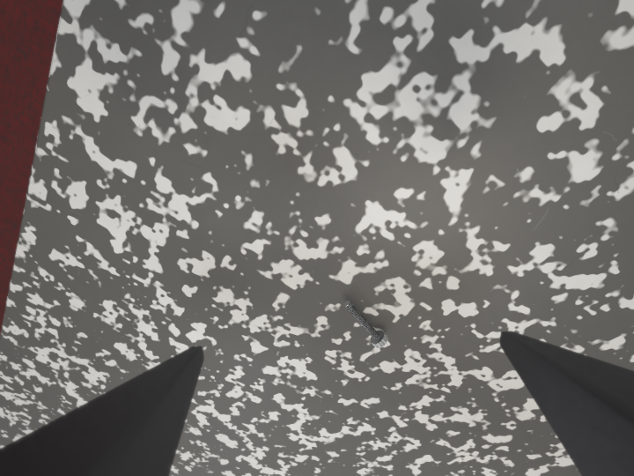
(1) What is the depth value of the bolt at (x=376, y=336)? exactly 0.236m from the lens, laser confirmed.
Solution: I'll go with the given 0.236m.
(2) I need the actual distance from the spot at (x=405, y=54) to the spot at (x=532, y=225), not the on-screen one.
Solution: It comes to 0.111m.
